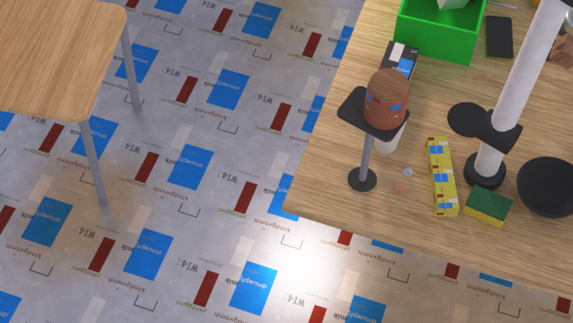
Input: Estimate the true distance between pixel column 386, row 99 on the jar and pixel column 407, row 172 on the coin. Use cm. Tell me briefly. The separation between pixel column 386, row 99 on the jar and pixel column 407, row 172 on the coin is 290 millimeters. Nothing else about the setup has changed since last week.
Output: It comes to 29 centimetres.
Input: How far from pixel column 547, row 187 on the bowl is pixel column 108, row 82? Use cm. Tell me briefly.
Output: It comes to 128 centimetres.
